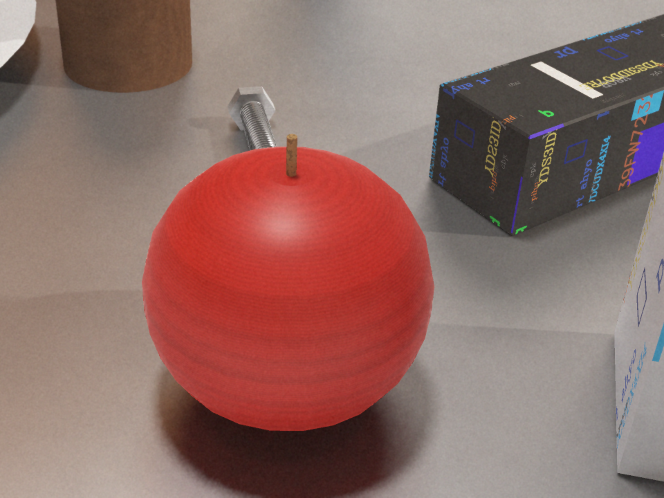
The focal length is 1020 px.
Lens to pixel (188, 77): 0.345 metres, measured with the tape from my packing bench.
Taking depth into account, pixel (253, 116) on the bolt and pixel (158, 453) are 0.127 metres apart.
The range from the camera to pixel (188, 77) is 0.345 metres.
